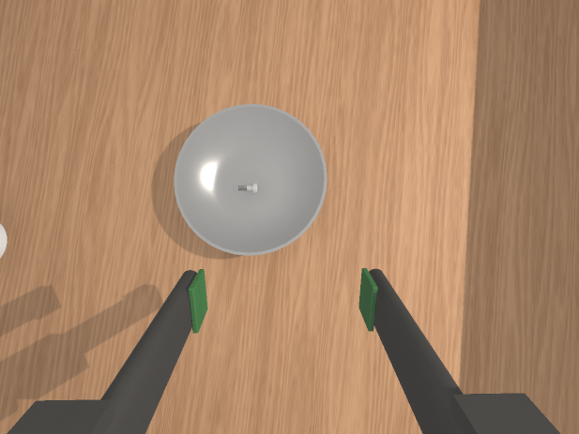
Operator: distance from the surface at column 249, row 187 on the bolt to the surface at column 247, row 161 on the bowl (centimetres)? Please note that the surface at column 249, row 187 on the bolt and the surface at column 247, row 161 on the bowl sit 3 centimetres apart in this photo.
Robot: I get 3 centimetres.
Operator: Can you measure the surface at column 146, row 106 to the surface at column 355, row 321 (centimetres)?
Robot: I get 31 centimetres.
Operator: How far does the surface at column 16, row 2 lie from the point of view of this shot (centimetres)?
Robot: That's 34 centimetres.
